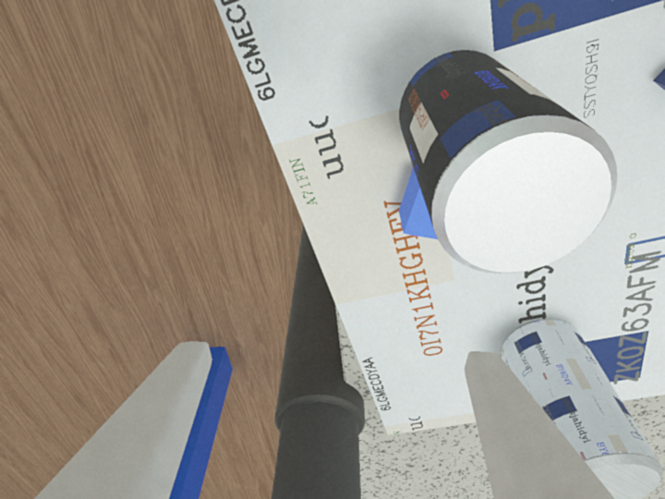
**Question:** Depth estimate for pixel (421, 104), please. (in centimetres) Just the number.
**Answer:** 20

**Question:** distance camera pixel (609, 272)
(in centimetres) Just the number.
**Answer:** 32

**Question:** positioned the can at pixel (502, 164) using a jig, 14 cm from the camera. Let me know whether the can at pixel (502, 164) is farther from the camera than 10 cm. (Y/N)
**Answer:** Y.

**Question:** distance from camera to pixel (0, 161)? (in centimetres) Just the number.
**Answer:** 122

